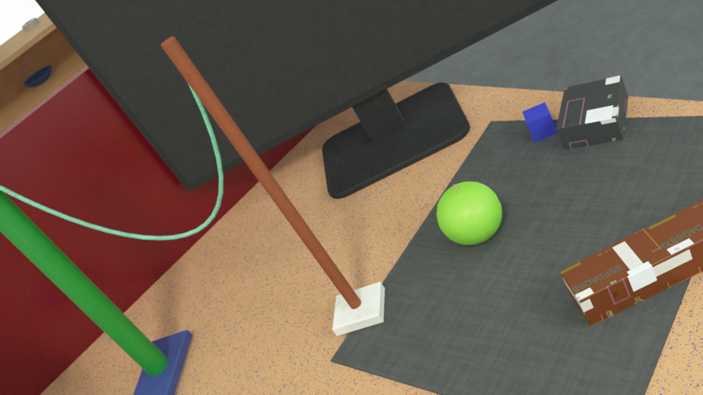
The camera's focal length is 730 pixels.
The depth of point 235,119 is 40.1 in.
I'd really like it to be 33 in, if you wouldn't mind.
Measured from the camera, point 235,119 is 40.1 in away.
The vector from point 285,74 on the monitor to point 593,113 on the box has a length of 16 in.
